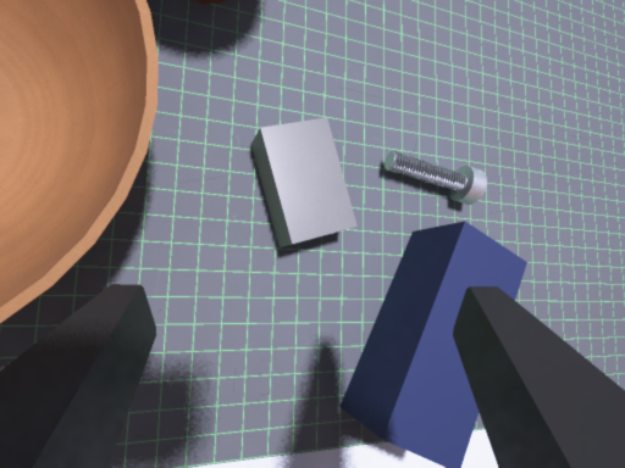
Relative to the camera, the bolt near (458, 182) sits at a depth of 199 mm.
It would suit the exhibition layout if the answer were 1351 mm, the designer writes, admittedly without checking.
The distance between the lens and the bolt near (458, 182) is 199 mm.
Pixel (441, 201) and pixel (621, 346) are 158 mm apart.
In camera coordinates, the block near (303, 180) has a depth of 163 mm.
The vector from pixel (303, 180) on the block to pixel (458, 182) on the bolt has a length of 87 mm.
